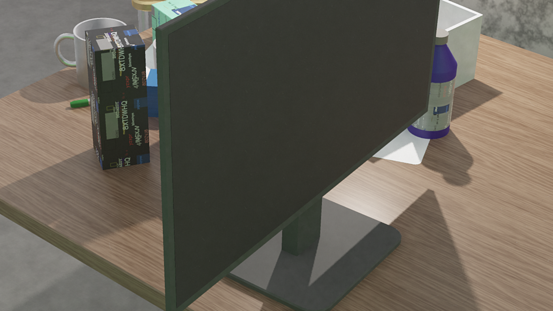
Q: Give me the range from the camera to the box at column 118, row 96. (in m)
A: Somewhere near 1.63 meters.
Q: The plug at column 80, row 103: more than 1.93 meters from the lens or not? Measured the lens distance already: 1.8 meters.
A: No
